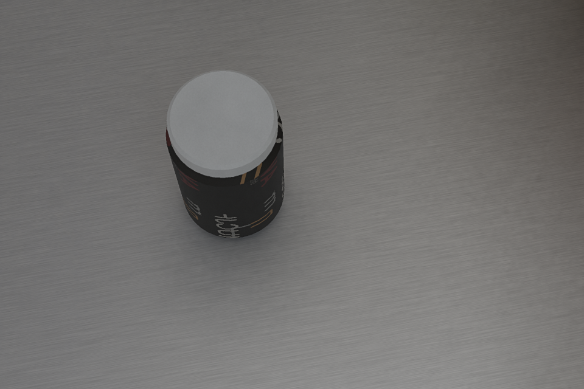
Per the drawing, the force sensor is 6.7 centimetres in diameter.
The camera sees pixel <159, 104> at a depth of 66.4 centimetres.
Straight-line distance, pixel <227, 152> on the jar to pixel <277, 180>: 6.3 centimetres.
